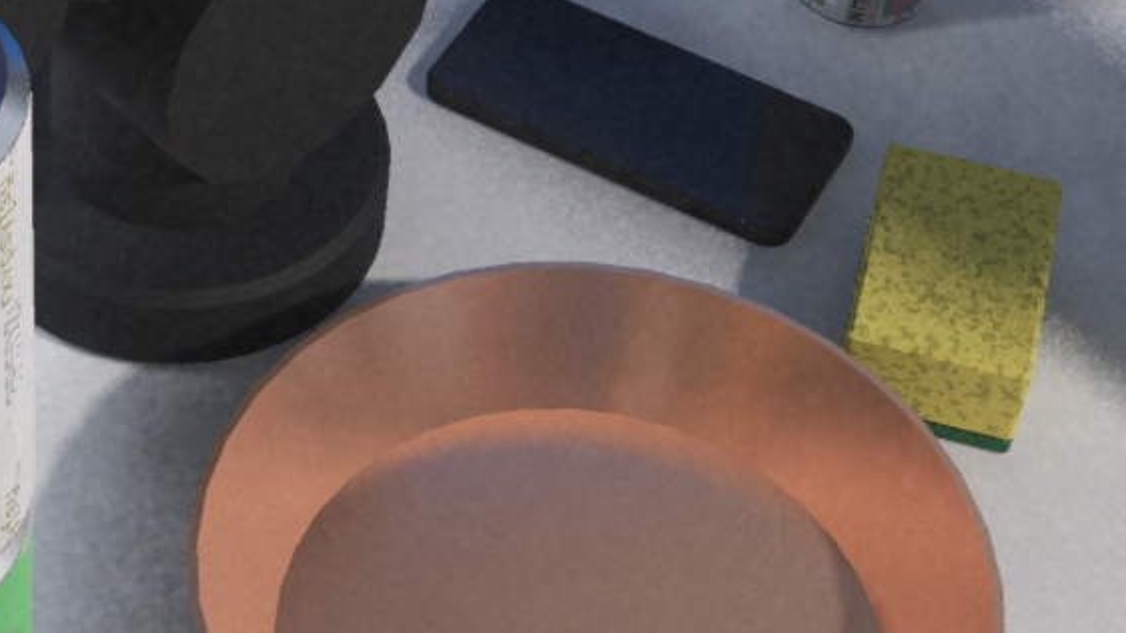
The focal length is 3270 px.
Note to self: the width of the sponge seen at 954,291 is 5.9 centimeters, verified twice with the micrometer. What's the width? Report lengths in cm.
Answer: 5.9
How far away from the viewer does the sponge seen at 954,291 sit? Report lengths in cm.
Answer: 105.7
